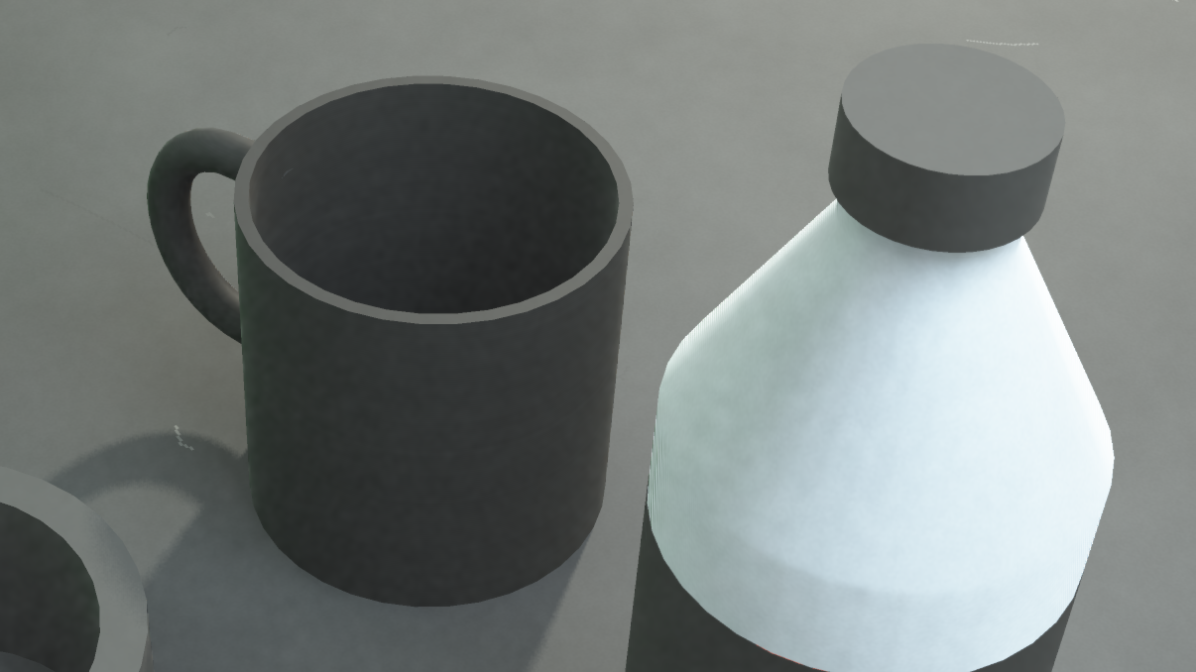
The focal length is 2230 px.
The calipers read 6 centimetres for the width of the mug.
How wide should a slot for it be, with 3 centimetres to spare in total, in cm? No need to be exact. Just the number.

9

